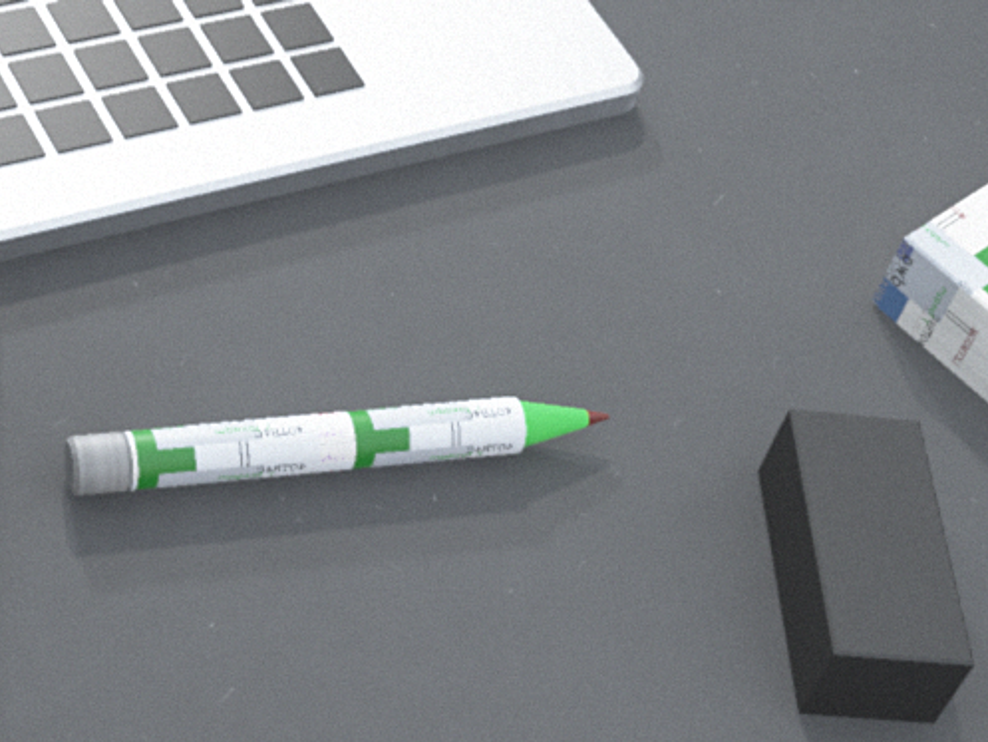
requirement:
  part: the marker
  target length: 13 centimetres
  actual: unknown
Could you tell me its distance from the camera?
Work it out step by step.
True size ≈ 14.0 cm
Endpoints: (66, 466), (607, 417)
Size in pixels = √((607 − 66)² + (466 − 417)²) = 543 px
Focal length ≈ 2390 px
Distance from the camera = focal length × true size ÷ size in pixels = 2390 × 14.0 ÷ 543 = 61.6 cm
